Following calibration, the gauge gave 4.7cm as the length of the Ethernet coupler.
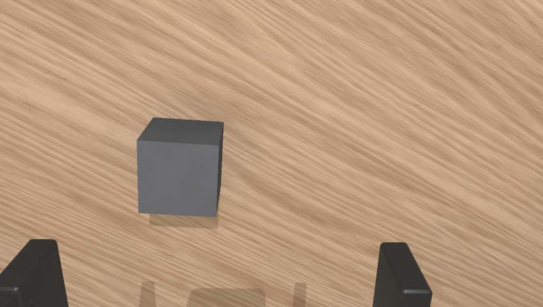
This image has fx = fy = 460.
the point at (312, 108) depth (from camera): 27.8cm
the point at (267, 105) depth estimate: 27.6cm
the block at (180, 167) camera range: 24.2cm
